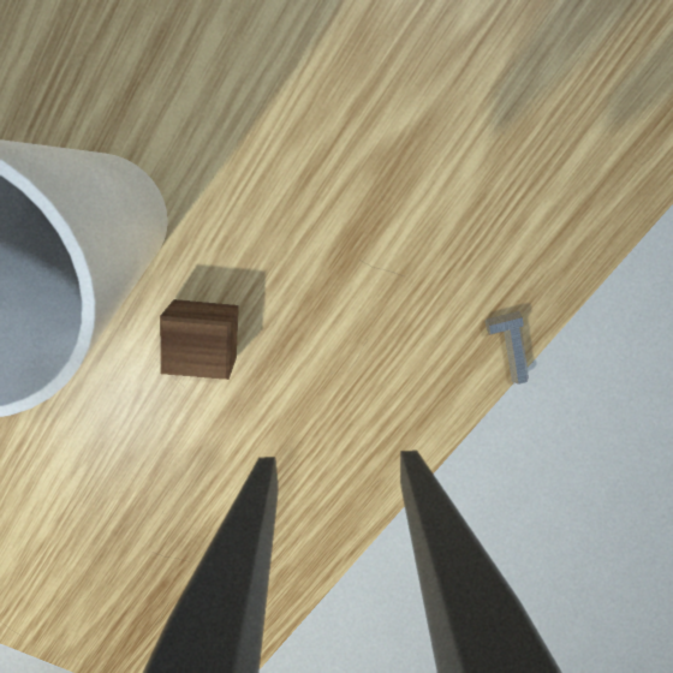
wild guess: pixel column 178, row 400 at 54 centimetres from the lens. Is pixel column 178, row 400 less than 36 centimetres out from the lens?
Yes
